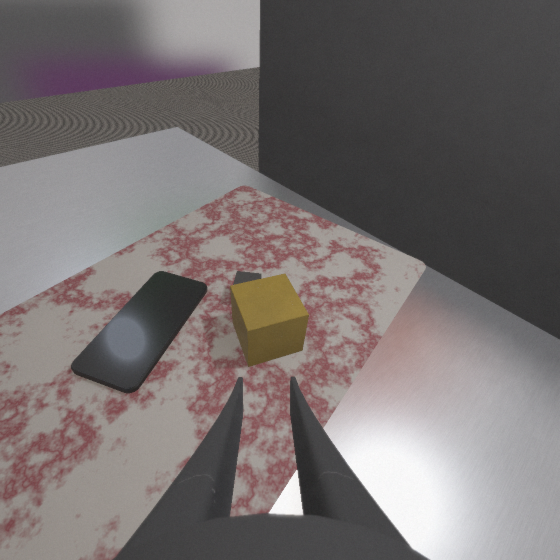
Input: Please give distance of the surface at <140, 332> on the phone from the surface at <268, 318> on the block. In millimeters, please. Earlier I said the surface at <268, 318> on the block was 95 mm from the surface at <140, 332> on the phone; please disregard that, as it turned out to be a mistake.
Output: 146 mm
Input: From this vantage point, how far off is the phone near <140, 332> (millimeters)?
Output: 347 mm
